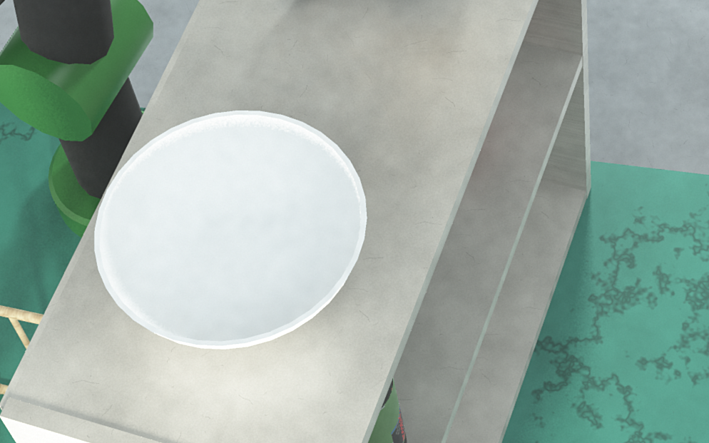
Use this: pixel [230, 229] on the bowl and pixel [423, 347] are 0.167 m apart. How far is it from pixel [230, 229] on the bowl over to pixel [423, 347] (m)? 0.167 m.
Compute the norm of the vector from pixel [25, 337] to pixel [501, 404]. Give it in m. 0.286 m.
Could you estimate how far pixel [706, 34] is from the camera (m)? 2.042 m.
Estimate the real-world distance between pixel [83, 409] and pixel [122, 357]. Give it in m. 0.029 m.
